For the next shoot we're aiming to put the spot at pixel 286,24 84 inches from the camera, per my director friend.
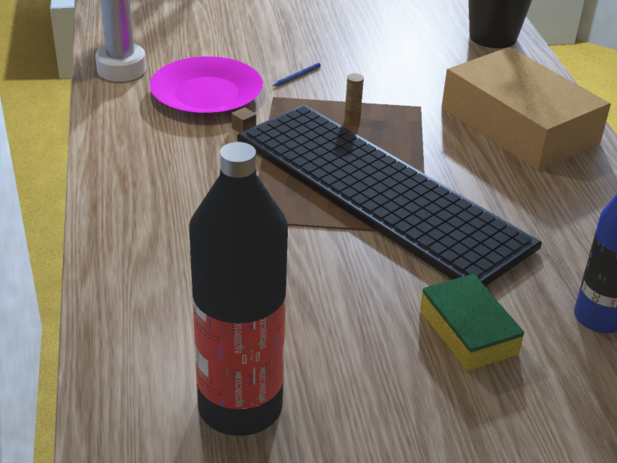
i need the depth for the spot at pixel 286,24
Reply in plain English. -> The scene depth at the spot at pixel 286,24 is 66.8 inches.
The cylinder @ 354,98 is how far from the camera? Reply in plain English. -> The distance between the lens and the cylinder @ 354,98 is 55.5 inches.
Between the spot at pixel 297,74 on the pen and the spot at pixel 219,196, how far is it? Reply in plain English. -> The 3D distance between the spot at pixel 297,74 on the pen and the spot at pixel 219,196 comes to 29.6 inches.
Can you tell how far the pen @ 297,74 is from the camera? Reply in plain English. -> The camera sees the pen @ 297,74 at a depth of 60.8 inches.
